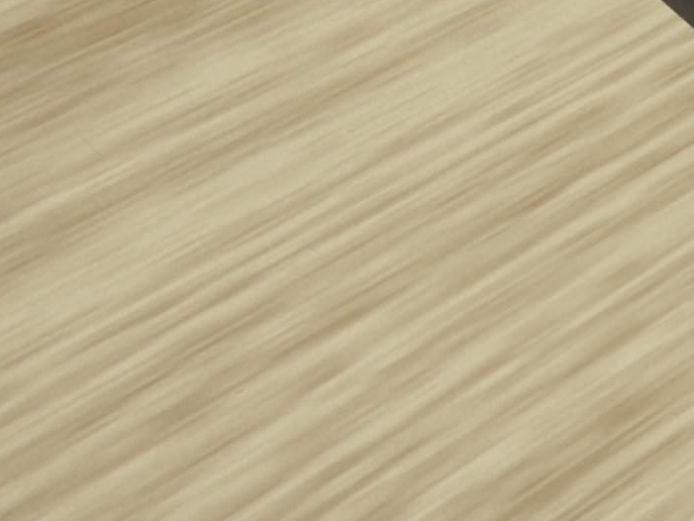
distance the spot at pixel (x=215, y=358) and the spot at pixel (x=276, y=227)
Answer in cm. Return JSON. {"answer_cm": 5.2}
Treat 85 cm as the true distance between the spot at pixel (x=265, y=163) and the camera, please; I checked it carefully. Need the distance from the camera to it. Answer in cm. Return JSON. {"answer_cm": 85}
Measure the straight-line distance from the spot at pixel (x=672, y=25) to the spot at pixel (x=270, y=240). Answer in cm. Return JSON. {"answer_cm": 17.6}
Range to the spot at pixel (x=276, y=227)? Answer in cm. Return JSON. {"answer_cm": 83.4}
